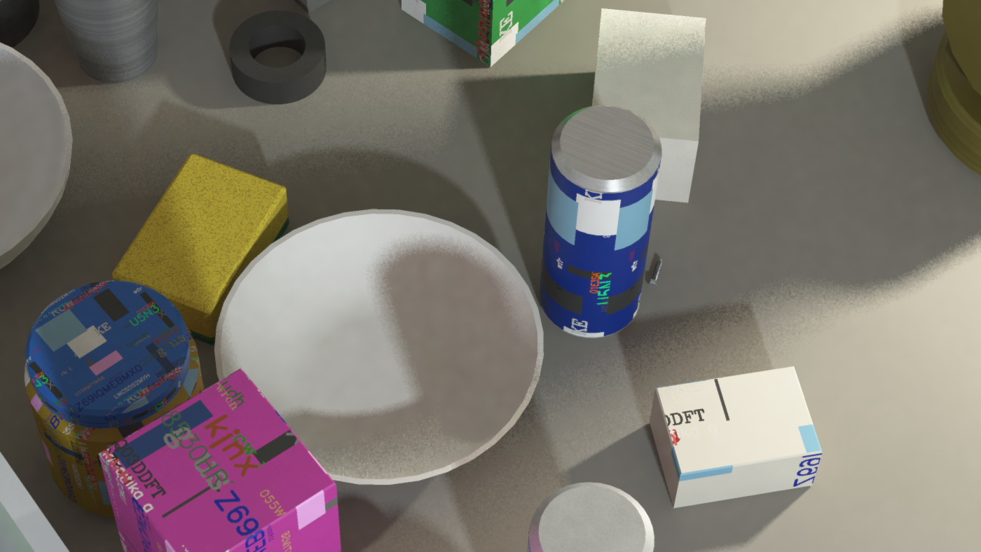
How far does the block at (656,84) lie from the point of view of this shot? about 1.123 meters
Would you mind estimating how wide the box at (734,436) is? about 0.077 meters
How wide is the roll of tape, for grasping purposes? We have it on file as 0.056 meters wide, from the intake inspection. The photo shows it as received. 0.056 meters
